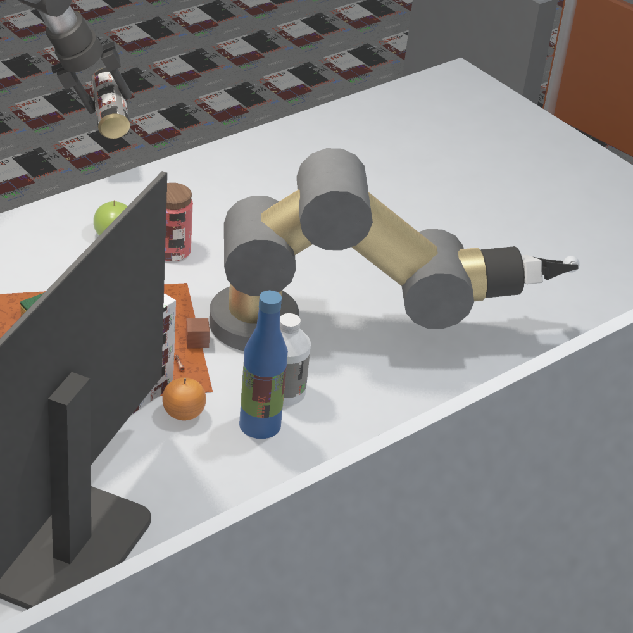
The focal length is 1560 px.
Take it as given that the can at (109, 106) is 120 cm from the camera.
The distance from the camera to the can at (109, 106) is 120 cm.
